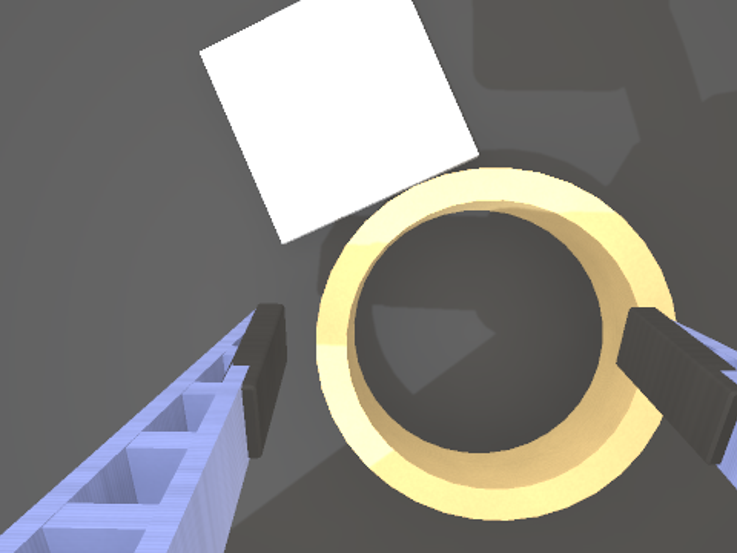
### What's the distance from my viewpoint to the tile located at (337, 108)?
146 mm

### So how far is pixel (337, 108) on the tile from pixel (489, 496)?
119 mm

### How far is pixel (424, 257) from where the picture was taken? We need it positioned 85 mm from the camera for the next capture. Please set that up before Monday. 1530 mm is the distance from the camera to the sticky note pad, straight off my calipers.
150 mm

